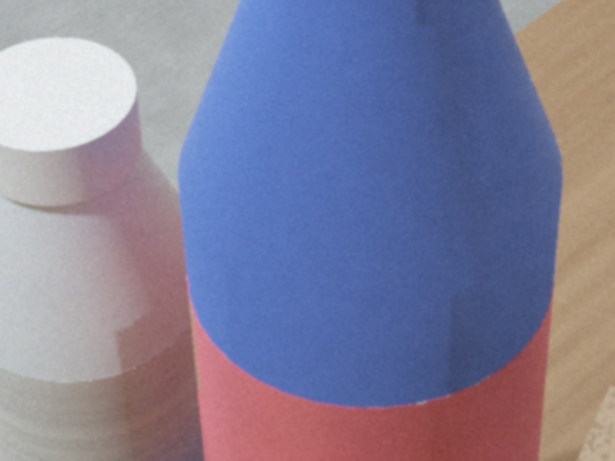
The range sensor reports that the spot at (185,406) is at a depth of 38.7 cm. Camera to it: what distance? 38.7 cm
